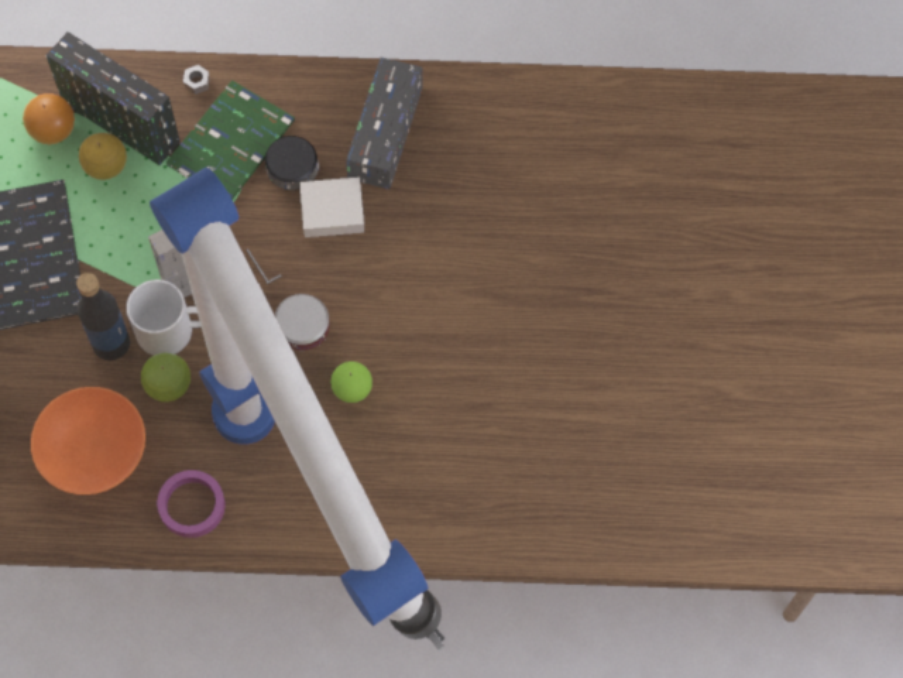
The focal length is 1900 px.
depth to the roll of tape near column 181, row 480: 9 feet.
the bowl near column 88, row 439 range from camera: 10 feet.
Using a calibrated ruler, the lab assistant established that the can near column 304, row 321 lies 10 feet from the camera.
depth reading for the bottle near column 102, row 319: 10 feet.
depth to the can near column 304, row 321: 10 feet.
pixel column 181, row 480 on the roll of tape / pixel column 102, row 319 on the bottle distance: 1 foot.
